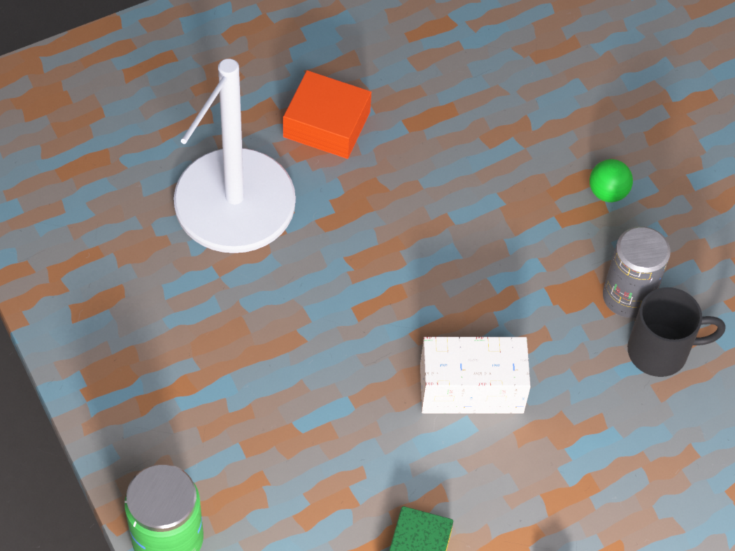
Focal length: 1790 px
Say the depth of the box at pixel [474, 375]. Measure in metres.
2.16 m

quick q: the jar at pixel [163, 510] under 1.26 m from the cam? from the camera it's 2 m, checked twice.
No

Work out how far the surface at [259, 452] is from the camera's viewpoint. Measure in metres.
2.18 m

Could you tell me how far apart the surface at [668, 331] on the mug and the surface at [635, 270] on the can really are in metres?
0.13 m

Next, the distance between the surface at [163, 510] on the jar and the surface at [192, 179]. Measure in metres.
0.53 m

